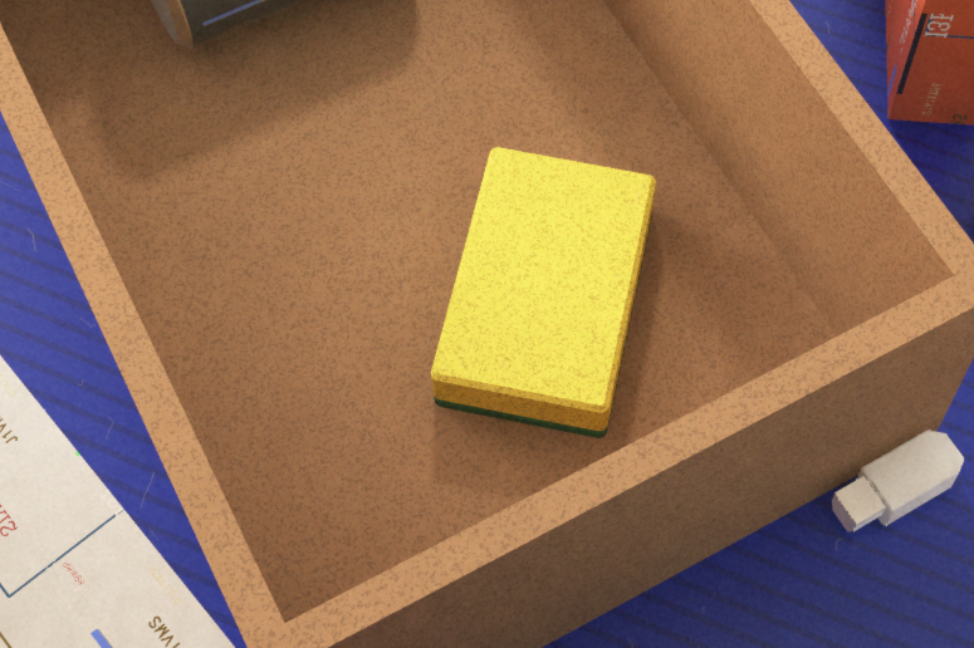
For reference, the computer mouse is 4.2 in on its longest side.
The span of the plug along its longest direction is 2 in.
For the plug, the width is 0.9 in.
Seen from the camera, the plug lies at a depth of 25.1 in.
